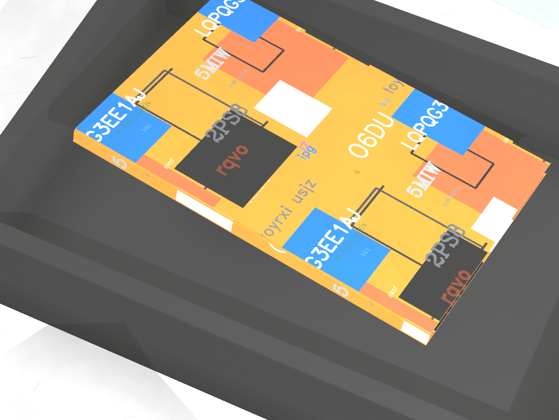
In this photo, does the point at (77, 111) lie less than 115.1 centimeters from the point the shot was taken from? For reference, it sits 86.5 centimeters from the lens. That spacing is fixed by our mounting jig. yes
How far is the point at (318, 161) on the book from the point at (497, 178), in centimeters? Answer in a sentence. The straight-line distance between the point at (318, 161) on the book and the point at (497, 178) is 9.4 centimeters.
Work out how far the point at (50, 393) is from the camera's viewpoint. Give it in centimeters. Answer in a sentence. The distance from the camera to the point at (50, 393) is 79.8 centimeters.
